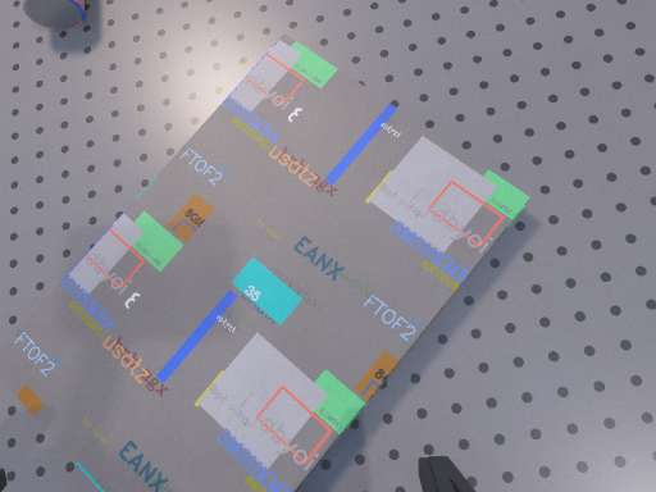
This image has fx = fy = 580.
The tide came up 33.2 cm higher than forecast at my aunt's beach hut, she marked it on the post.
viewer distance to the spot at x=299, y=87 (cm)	23.9
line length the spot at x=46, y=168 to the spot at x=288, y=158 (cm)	11.5
